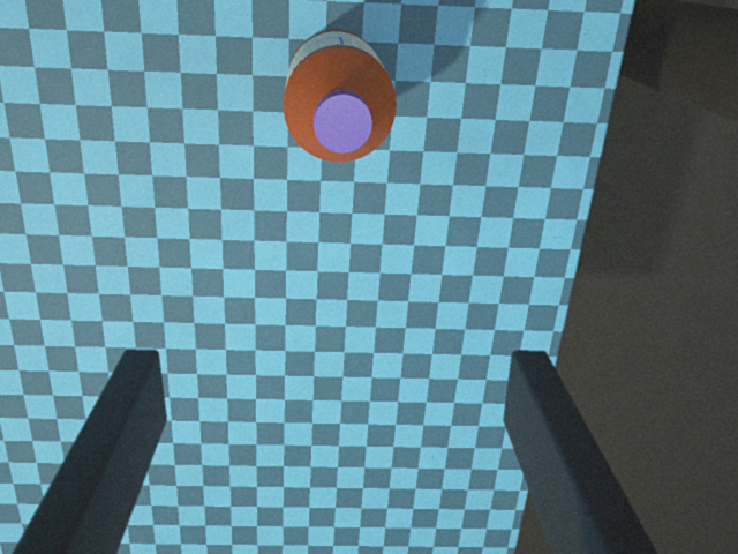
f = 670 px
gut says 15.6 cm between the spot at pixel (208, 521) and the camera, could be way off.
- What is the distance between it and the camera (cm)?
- Roughly 64.3 cm from the viewpoint.
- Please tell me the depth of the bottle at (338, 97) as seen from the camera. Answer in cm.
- 34.2 cm from the camera.
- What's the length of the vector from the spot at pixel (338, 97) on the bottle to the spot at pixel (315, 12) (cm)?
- About 14.3 cm.
